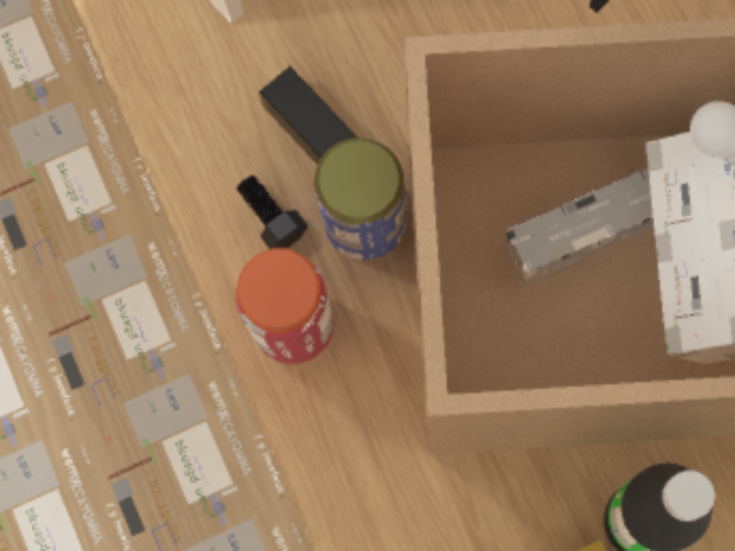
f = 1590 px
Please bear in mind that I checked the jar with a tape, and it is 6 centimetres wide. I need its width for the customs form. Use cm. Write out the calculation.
True size = 6.0 cm, as given
So the width is 6.0 cm.
